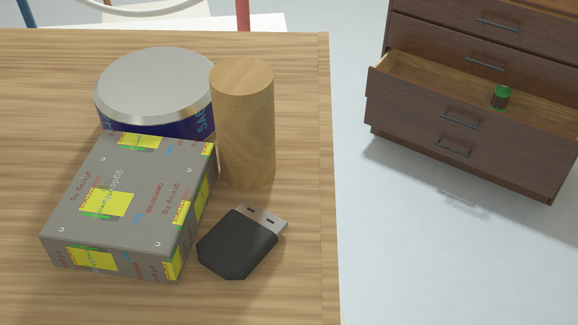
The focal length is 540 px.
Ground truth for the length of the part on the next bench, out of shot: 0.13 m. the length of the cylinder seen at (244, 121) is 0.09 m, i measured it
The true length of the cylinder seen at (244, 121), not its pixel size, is 0.09 m.
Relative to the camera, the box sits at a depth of 0.32 m.
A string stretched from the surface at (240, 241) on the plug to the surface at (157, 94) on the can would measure 0.13 m.
